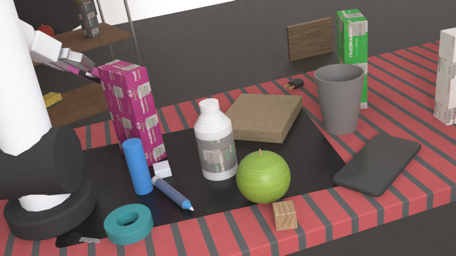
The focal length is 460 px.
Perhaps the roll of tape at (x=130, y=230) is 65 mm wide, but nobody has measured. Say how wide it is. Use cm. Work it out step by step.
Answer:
Distance from the camera ≈ 63.5 cm
Opposite edges: (105, 232), (151, 216)
Size in pixels = sqrt((151 - 105)^2 + (232 - 216)^2) = 49 px
True size = distance from the camera * size in pixels / focal length = 63.5 * 49 / 460 = 6.8 cm
